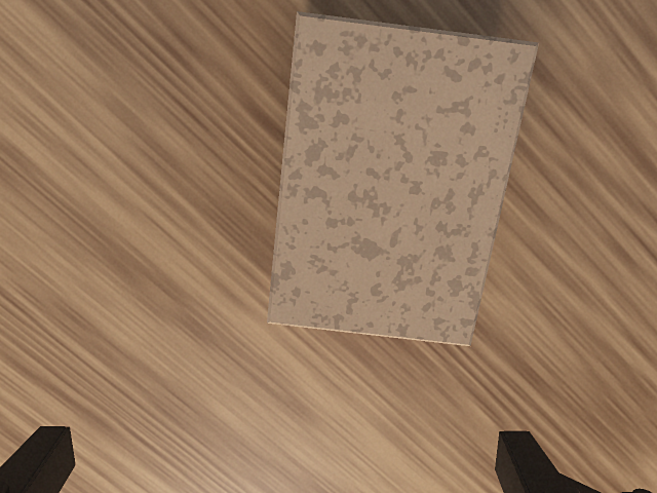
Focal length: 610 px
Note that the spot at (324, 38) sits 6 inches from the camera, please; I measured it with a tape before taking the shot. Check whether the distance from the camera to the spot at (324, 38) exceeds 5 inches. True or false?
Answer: true
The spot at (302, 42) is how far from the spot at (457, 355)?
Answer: 5 inches
